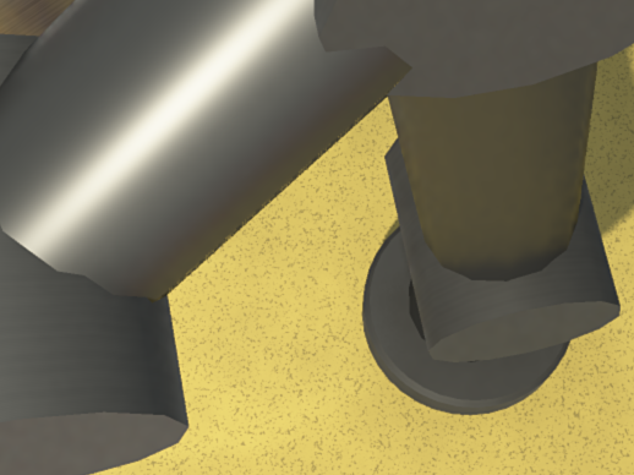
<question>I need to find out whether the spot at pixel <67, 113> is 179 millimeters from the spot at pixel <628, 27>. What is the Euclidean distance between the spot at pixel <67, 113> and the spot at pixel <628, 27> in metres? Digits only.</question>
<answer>0.16</answer>
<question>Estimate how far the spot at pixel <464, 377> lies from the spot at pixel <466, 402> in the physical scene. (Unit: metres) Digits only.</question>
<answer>0.016</answer>
